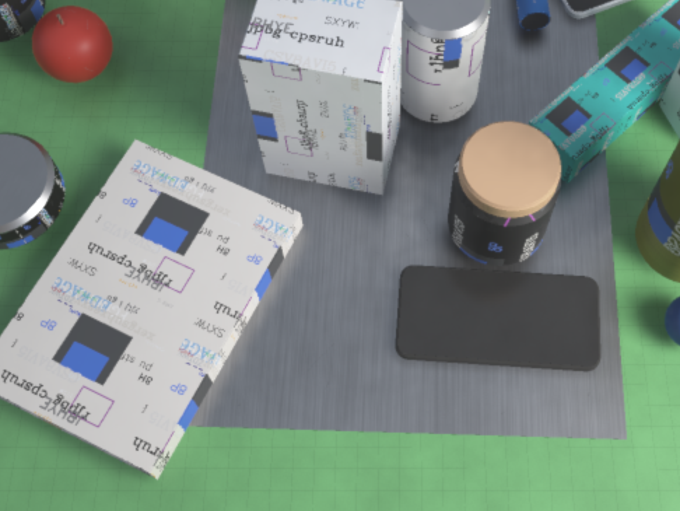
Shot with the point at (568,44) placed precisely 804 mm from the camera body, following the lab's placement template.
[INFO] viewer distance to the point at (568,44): 804 mm
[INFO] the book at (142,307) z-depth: 706 mm
